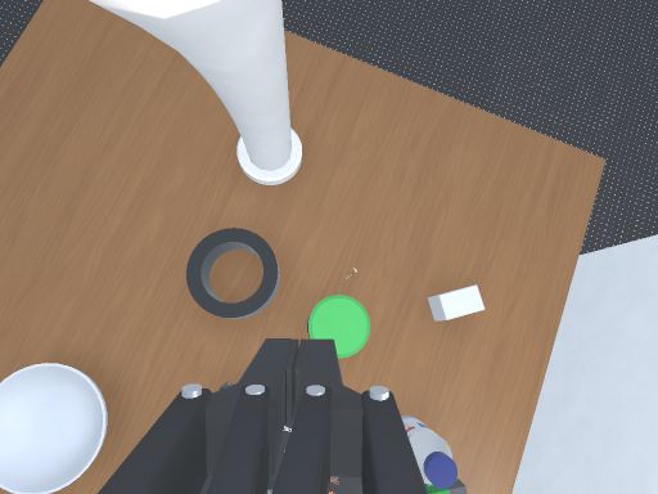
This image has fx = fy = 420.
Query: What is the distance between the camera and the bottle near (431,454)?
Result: 0.418 m
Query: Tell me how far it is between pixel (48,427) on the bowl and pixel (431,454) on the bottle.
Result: 0.453 m
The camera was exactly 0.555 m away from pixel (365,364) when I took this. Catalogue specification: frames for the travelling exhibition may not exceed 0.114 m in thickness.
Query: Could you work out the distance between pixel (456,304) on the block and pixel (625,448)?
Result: 0.432 m
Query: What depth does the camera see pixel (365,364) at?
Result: 0.555 m
